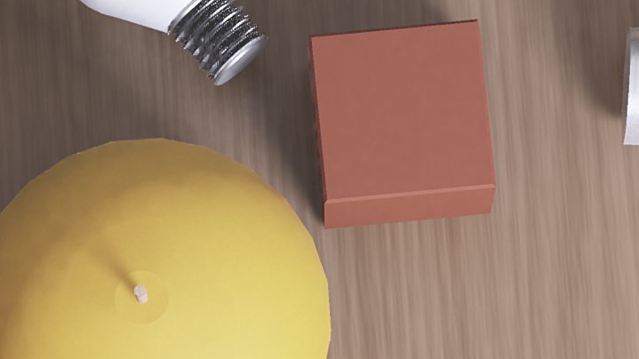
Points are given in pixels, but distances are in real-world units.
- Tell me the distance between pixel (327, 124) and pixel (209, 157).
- 0.032m or so.
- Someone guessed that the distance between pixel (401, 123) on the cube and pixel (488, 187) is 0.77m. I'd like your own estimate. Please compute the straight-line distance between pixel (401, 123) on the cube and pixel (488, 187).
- approx 0.024m
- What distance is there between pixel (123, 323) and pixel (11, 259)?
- 0.031m
